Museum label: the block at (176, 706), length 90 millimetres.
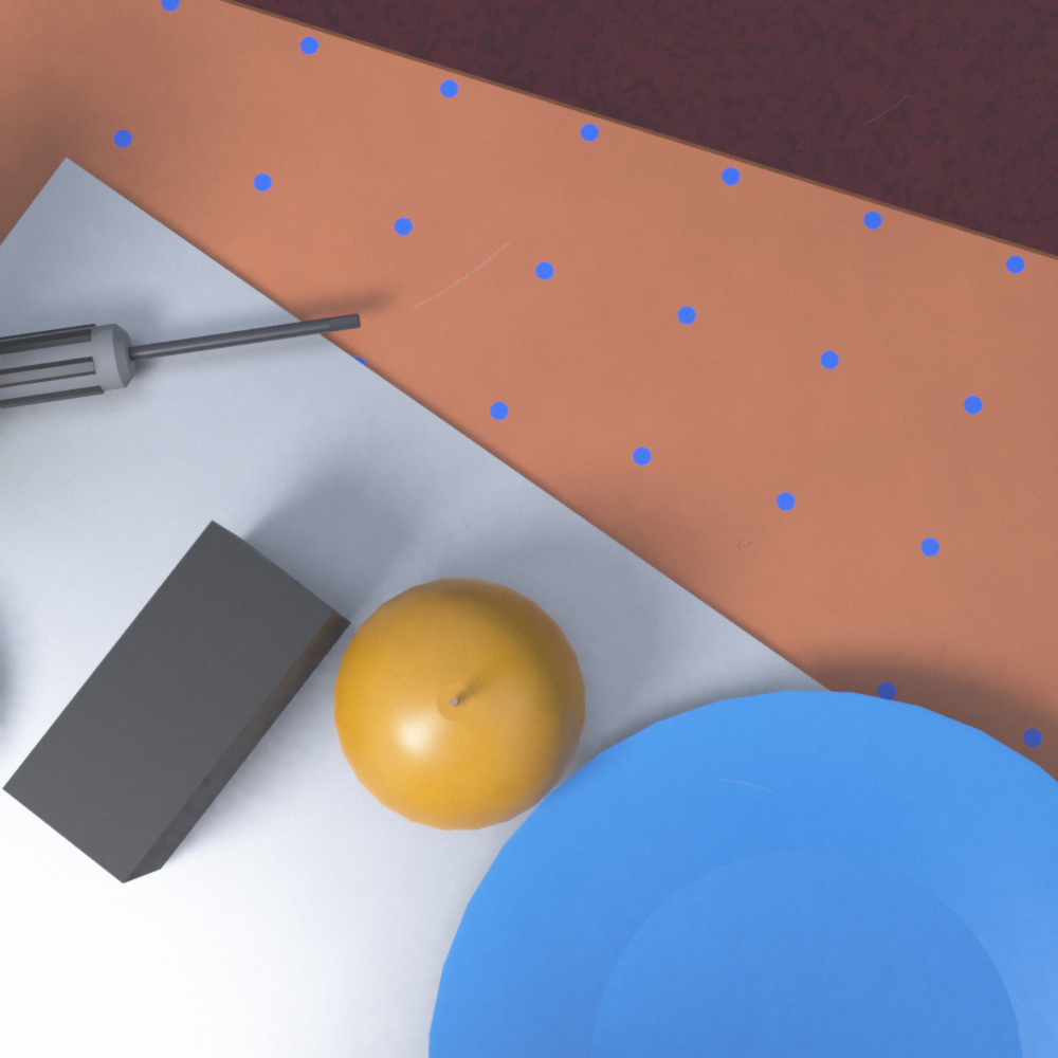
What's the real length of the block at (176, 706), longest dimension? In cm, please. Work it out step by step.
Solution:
Real span = 9.0 cm (your figure)
Answer: 9.0 cm
